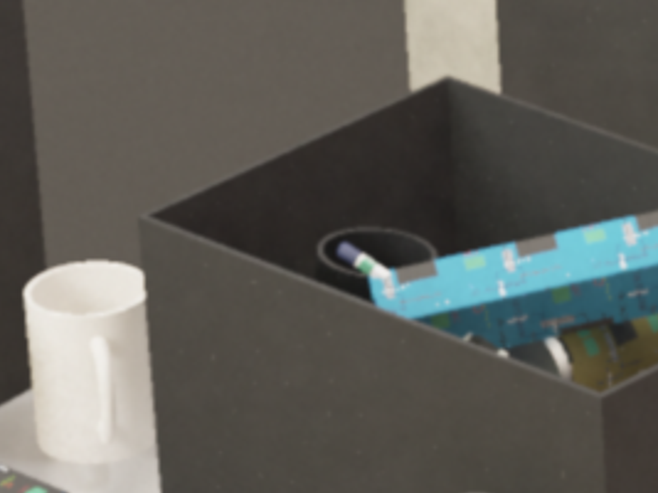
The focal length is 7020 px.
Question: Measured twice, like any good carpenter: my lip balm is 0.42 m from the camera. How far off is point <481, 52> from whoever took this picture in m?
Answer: 6.95 meters.

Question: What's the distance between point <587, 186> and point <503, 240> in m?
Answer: 0.1 meters.

